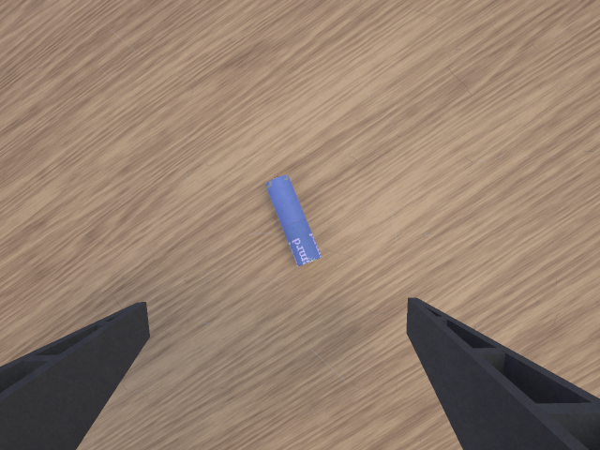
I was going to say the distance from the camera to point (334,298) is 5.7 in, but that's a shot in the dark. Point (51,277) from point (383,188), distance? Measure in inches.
Approx. 8.3 in.
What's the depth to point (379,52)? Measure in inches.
Approx. 8.1 in.
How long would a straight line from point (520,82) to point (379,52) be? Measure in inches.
Approx. 3.1 in.
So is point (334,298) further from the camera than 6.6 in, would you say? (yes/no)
Yes.
